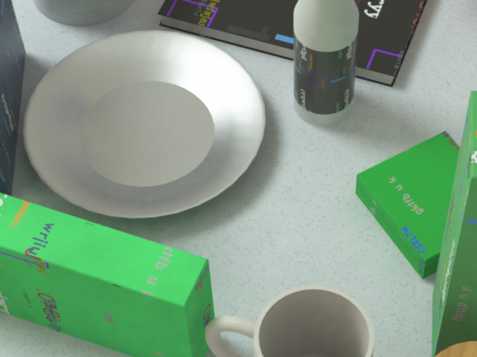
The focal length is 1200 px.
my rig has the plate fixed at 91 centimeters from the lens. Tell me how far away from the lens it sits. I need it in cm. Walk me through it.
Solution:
Distance from the camera ≈ 91.0 cm (given)
No estimate is needed, so the answer is 91.0 cm.
